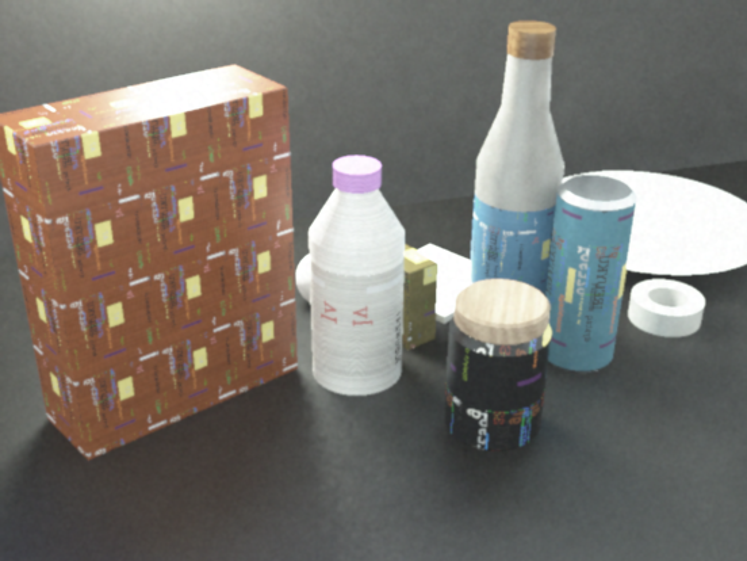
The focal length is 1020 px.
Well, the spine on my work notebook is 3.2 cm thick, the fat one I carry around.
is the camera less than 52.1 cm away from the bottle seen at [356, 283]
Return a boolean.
False
